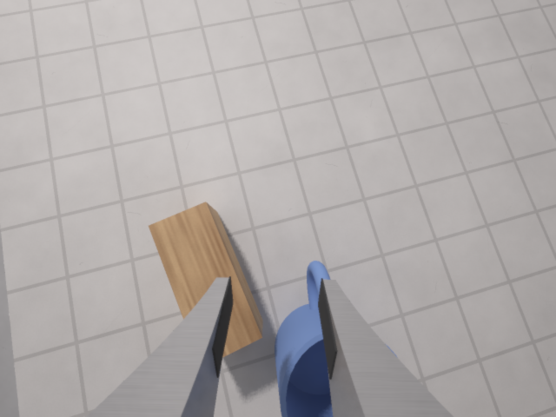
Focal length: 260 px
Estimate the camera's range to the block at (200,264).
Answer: Approximately 0.175m.
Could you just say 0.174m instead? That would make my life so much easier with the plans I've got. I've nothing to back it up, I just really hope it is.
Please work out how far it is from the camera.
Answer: Approximately 0.175m.
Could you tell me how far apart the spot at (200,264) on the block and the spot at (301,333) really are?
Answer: Approximately 0.079m.
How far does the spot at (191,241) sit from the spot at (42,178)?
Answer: Approximately 0.161m.
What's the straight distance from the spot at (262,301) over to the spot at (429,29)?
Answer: Approximately 0.322m.
